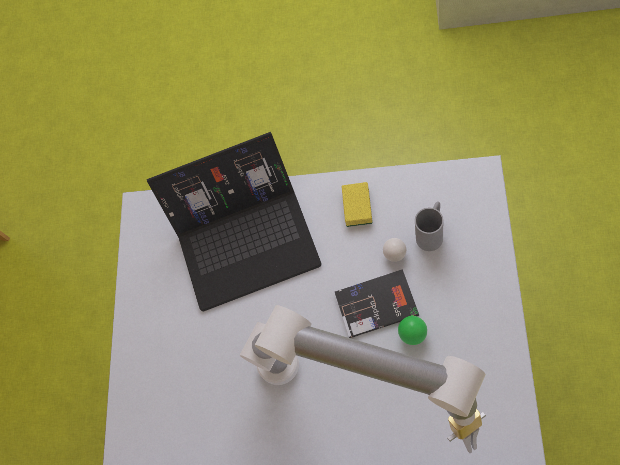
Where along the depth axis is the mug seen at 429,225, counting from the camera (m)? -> Around 1.84 m
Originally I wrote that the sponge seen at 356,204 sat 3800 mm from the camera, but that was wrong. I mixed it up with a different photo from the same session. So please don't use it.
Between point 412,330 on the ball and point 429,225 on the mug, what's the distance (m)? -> Around 0.28 m
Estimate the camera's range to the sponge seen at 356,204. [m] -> Around 1.87 m
